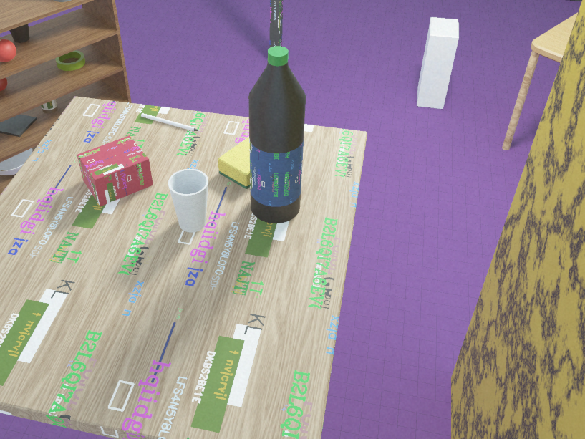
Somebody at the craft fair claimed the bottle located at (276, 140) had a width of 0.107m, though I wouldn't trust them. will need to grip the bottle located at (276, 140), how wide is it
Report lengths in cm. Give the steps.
Distance from the camera ≈ 101.6 cm
Edges: (249, 134), (303, 134)
Span in the image = 303 - 249 = 54 px
Focal length ≈ 650 px
True span = distance from the camera · span in the image / focal length = 101.6 · 54 / 650 = 8.4 cm
